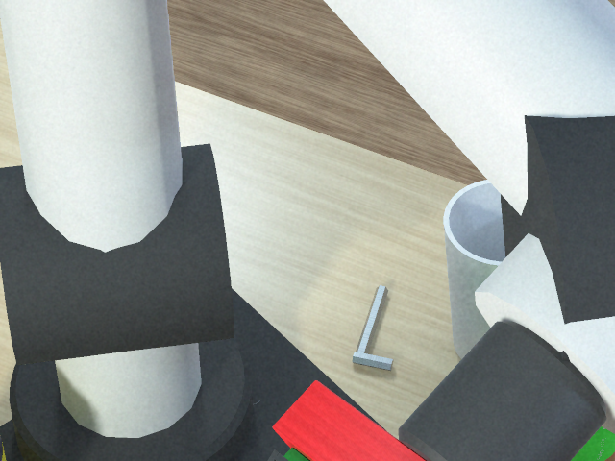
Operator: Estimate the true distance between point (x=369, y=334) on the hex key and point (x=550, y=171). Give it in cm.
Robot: About 50.6 centimeters
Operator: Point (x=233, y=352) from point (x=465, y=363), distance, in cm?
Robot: About 43.7 centimeters
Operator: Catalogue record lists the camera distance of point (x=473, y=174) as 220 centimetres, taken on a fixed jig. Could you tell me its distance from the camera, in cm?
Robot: 220 centimeters
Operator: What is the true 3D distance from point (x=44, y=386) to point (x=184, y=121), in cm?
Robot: About 25.9 centimeters
